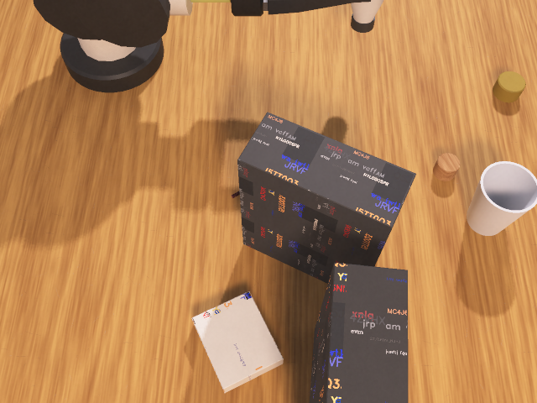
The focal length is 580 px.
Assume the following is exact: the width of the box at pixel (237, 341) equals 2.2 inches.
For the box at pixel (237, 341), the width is 2.2 inches.
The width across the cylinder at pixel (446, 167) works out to 0.9 inches.
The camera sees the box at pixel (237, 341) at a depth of 20.1 inches.
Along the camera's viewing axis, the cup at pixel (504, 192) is 22.6 inches out.
